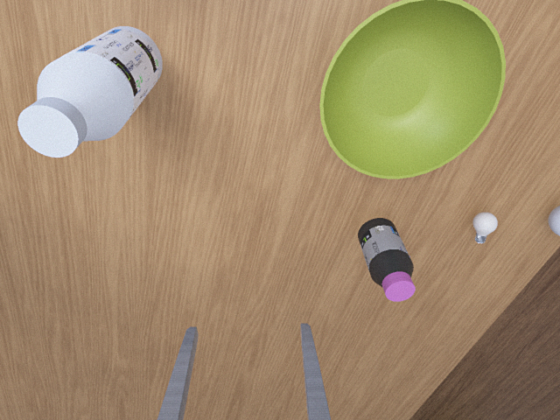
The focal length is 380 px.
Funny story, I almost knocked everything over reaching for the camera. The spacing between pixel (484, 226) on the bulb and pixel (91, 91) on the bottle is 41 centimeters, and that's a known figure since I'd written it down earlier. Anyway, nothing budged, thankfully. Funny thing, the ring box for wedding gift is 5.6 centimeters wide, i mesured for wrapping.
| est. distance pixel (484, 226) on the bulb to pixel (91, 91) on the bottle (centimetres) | 41 |
